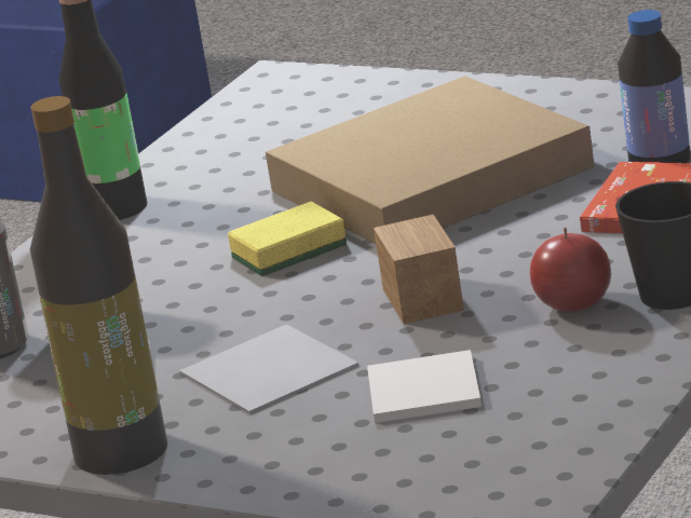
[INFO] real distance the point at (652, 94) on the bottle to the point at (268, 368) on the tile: 1.6 feet
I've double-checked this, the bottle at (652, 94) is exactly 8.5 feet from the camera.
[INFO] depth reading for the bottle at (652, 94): 8.5 feet
